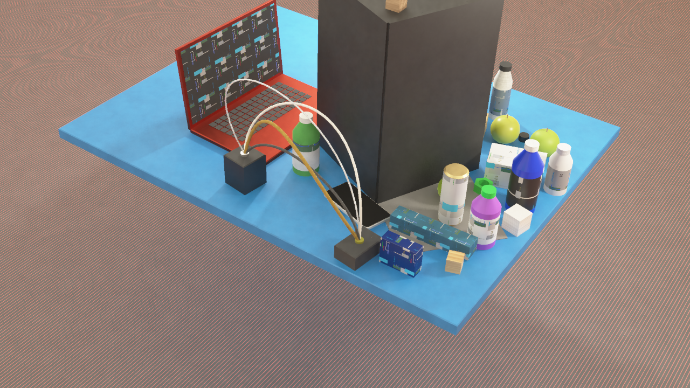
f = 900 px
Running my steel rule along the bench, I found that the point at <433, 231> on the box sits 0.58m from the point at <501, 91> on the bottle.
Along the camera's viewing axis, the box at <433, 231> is 2.07m out.
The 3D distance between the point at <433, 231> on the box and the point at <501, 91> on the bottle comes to 0.58m.
